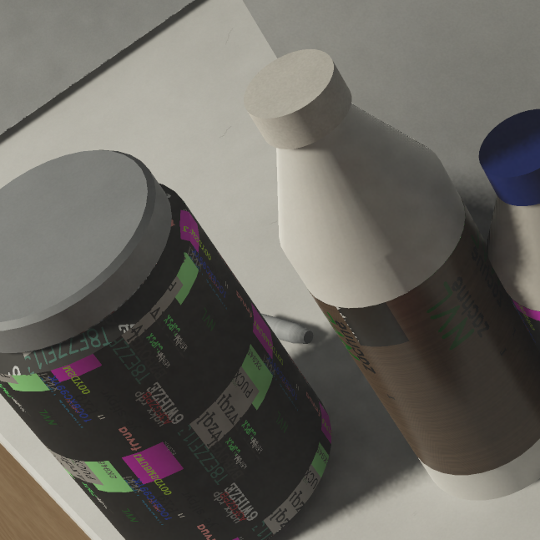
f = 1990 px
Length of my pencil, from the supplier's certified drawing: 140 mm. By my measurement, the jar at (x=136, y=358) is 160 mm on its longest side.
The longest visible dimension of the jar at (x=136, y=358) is 160 mm.
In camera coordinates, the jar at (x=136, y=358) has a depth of 670 mm.
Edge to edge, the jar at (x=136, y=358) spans 89 mm.
